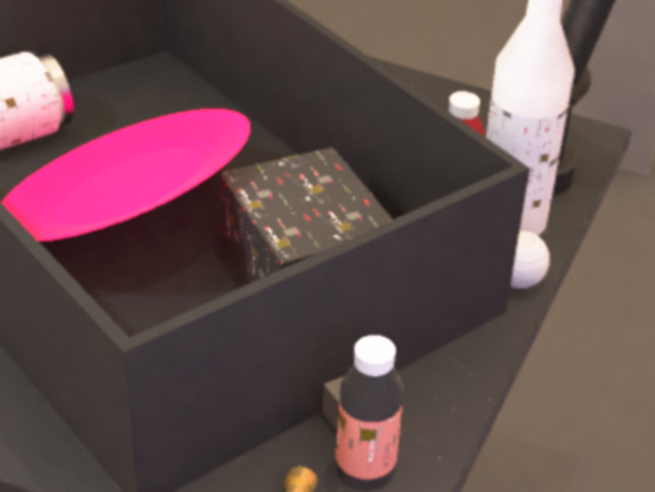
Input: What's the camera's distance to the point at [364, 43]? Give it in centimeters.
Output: 307.1 centimeters
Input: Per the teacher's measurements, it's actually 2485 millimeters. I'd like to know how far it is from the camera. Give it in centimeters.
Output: 248.5 centimeters
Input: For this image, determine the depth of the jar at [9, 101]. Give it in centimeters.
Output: 105.2 centimeters
